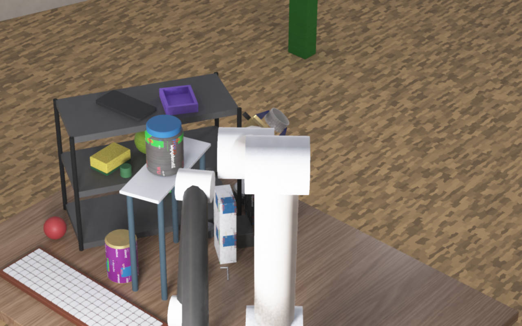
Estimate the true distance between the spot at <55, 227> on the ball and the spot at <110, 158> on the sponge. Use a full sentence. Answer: As the crow flies, the spot at <55, 227> on the ball to the spot at <110, 158> on the sponge is 0.22 meters.
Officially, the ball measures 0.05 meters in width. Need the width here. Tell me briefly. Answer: For the ball, the width is 0.05 meters.
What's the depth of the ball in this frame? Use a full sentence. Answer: In camera coordinates, the ball has a depth of 2.81 meters.
